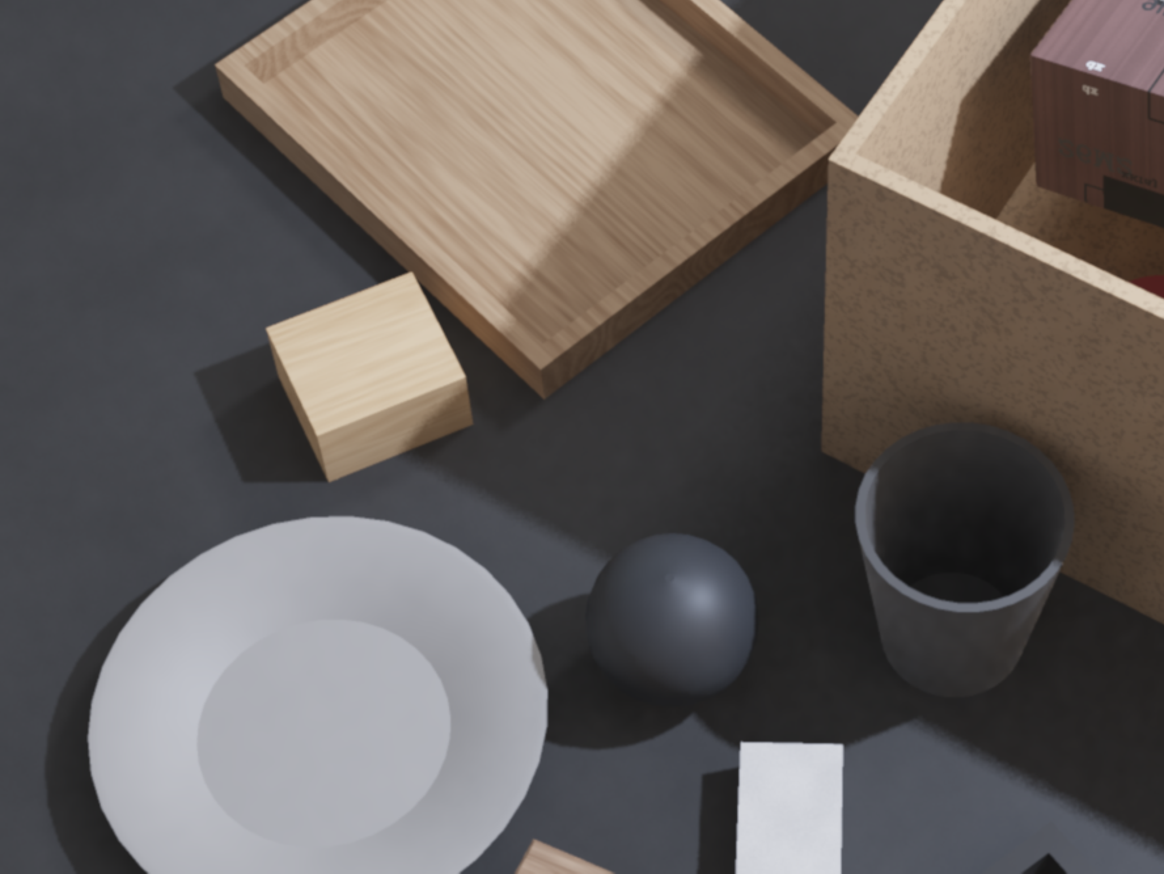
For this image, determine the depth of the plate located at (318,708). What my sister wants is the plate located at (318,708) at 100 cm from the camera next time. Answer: 98.9 cm
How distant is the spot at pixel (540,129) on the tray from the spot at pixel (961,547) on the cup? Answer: 24.2 cm
